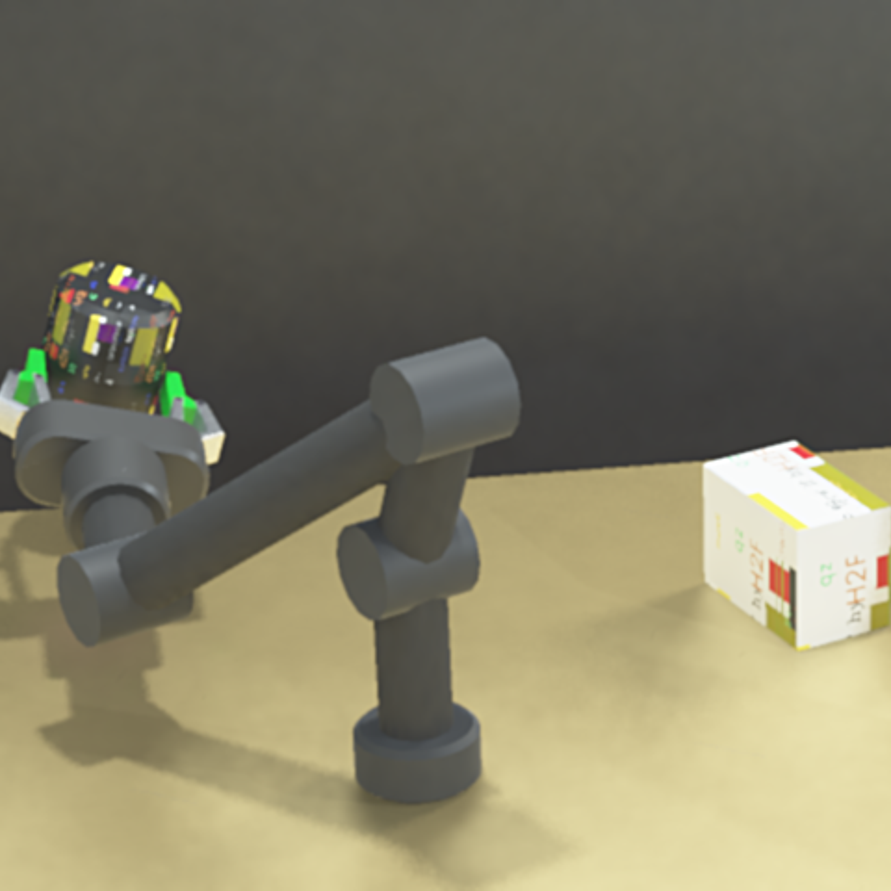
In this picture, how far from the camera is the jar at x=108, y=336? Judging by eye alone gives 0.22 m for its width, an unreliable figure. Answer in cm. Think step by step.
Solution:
Actual size ≈ 7.8 cm
Opposite edges: (49, 322), (168, 351)
Size in pixels = sqrt((168 - 49)^2 + (351 - 322)^2) = 122 px
Focal length ≈ 3640 px
Depth = focal length * actual size / size in pixels = 3640 * 7.8 / 122 = 232.7 cm
